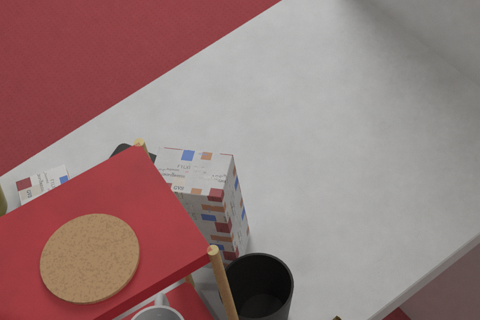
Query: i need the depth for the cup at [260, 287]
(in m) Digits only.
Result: 1.122
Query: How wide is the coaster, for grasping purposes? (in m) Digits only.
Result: 0.094
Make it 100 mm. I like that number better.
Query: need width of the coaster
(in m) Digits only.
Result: 0.094
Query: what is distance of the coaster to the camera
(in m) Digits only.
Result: 0.82
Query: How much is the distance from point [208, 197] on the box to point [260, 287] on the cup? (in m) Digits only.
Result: 0.172
